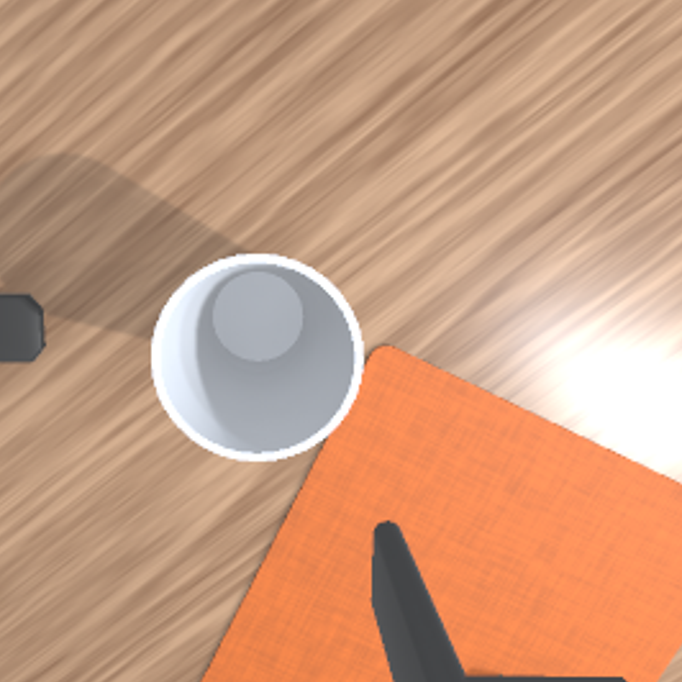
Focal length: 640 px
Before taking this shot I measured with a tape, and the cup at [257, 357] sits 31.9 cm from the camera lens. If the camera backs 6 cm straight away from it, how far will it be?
It works out to 37.9 cm.
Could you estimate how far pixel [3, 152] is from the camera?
The scene depth at pixel [3, 152] is 28.8 cm.
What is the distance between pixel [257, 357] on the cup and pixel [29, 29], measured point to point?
The straight-line distance between pixel [257, 357] on the cup and pixel [29, 29] is 18.9 cm.
